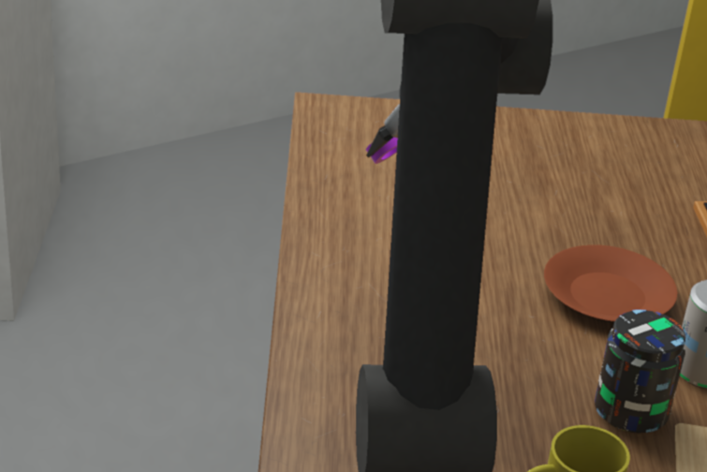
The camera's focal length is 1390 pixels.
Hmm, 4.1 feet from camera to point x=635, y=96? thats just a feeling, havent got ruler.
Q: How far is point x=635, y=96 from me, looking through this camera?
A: 14.1 feet
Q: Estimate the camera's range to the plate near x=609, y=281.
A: 5.8 feet
